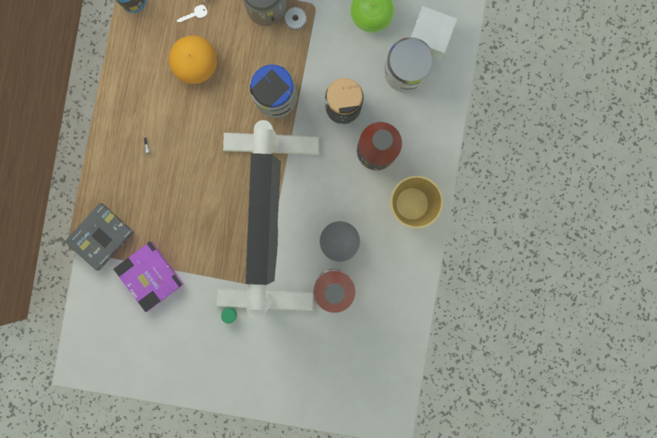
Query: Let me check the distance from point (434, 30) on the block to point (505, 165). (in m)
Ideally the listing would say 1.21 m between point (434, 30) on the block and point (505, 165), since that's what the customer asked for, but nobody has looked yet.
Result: 1.02 m
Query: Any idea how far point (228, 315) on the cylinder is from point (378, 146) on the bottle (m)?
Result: 0.39 m
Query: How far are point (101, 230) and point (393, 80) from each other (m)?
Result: 0.54 m
